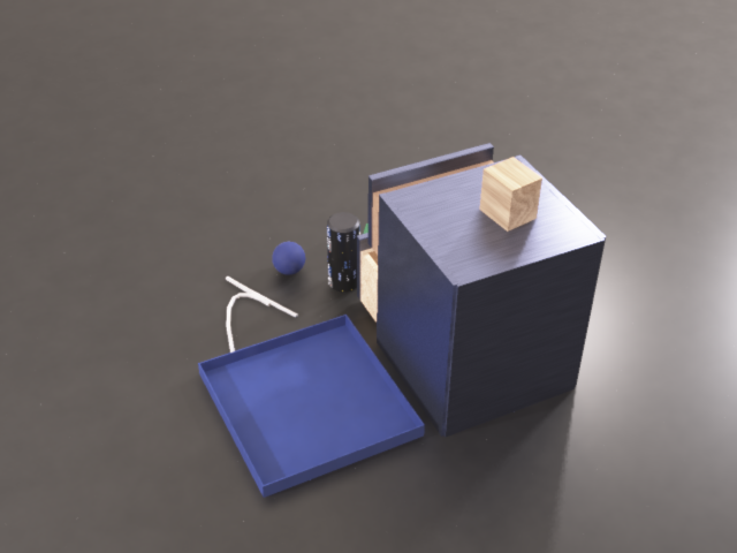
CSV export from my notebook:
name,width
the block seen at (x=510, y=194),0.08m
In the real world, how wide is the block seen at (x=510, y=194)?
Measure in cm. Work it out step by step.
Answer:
Real size ≈ 8.0 cm (your figure)
No estimate is needed, so the answer is 8.0 cm.
